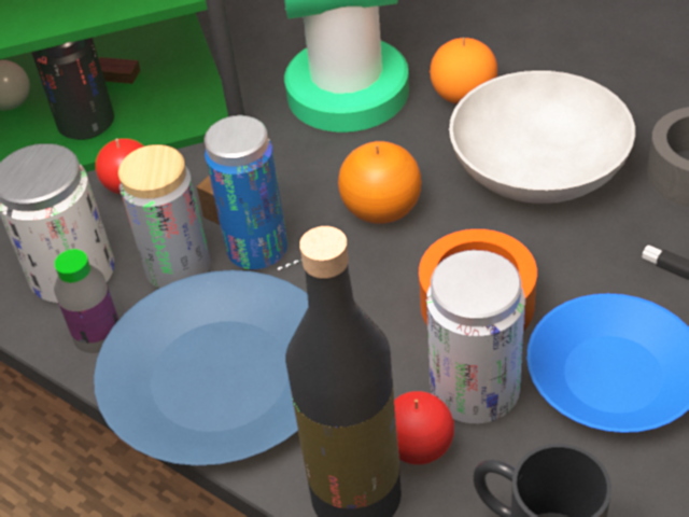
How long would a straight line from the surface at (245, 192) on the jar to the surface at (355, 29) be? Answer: roughly 0.259 m
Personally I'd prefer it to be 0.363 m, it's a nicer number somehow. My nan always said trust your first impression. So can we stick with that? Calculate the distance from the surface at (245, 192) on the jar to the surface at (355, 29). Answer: About 0.259 m, straight-line.
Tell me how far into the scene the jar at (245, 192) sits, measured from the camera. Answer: Approximately 1.057 m.
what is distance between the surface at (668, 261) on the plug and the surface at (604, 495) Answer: Close to 0.32 m.
